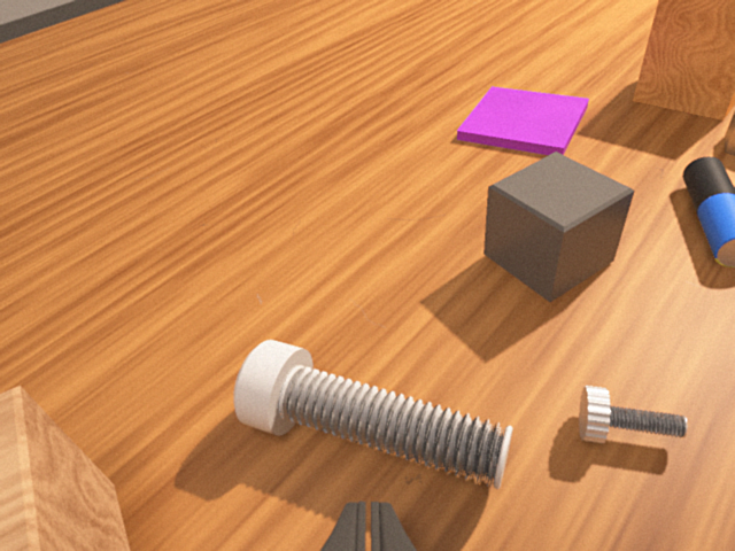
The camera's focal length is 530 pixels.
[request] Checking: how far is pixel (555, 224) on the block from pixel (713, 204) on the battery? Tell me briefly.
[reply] It comes to 0.074 m.
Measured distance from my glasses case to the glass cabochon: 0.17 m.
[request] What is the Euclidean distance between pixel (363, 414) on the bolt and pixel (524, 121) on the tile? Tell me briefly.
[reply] About 0.186 m apart.
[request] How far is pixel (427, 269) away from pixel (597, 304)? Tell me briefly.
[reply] They're about 0.06 m apart.
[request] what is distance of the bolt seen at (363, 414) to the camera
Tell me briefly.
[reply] Approximately 0.135 m.
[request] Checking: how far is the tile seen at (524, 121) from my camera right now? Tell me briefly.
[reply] 0.262 m.
